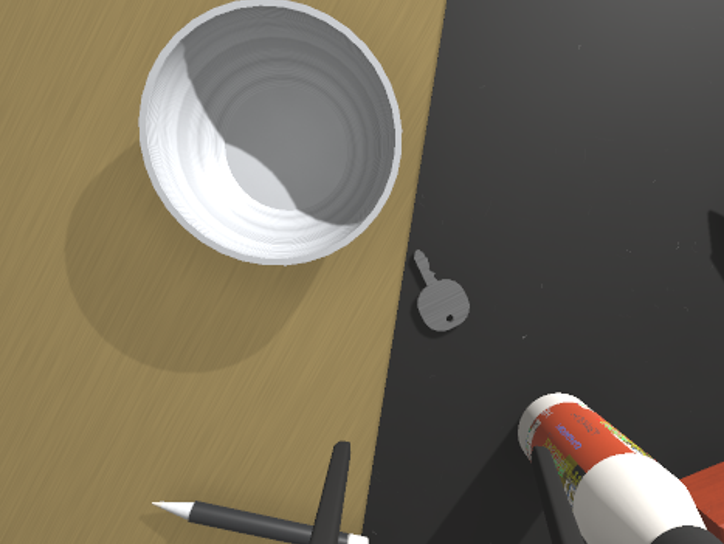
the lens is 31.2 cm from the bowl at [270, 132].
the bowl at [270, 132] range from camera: 31.2 cm
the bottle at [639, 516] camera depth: 19.7 cm
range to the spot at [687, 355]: 32.1 cm
